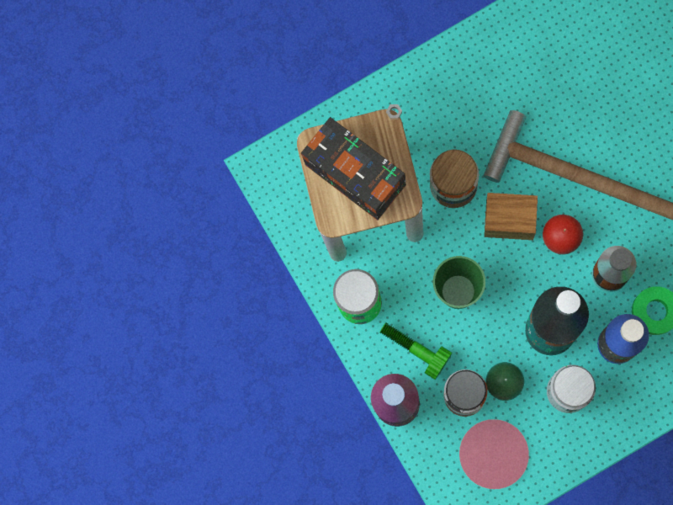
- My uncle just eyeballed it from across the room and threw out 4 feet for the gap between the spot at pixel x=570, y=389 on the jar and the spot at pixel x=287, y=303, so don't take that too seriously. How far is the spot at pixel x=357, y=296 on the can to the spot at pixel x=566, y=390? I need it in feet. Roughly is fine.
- Roughly 1 foot
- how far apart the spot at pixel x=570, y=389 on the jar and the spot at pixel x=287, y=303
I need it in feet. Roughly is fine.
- Roughly 3 feet
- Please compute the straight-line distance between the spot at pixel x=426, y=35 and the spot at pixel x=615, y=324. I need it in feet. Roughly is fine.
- Roughly 4 feet
